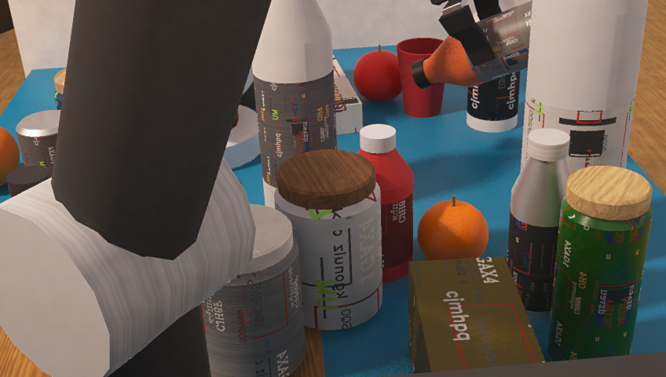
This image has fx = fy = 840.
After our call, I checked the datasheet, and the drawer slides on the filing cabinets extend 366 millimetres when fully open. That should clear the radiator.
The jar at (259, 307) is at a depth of 588 millimetres.
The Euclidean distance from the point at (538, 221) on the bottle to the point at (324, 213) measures 160 millimetres.
